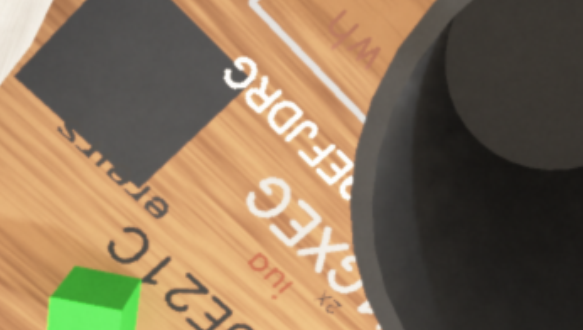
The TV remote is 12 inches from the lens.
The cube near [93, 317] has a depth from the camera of 9 inches.
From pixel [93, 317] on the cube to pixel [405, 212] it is 4 inches.
